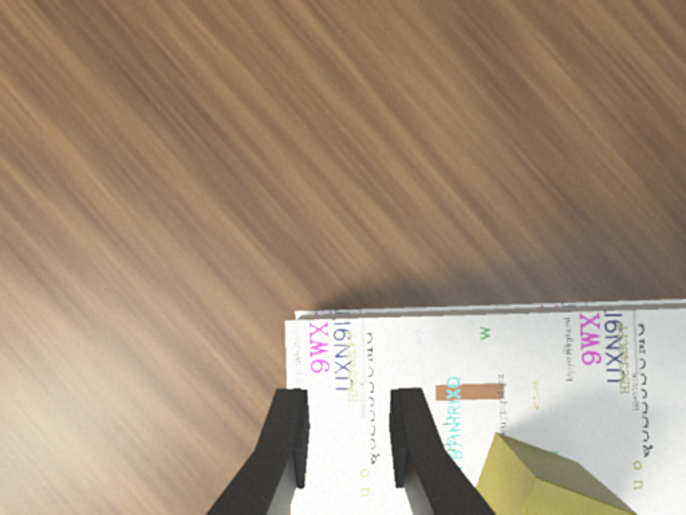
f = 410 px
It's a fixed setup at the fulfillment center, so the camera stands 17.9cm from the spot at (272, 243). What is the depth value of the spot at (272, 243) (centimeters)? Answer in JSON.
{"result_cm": 17.9}
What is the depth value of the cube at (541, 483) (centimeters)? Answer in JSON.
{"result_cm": 11.5}
